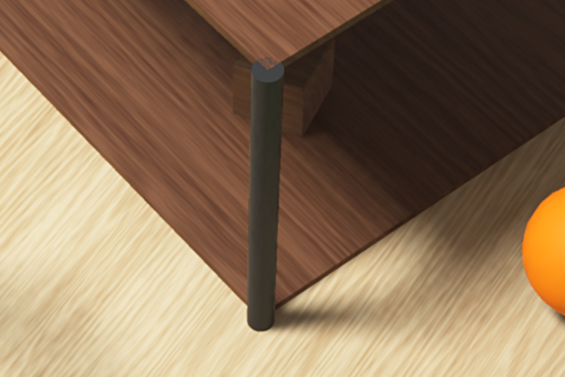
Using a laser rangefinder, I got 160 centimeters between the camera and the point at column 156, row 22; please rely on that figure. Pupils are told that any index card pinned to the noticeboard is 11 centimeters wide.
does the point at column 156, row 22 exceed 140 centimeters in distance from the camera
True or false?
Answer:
True.
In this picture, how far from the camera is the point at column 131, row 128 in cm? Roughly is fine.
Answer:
About 153 centimeters.
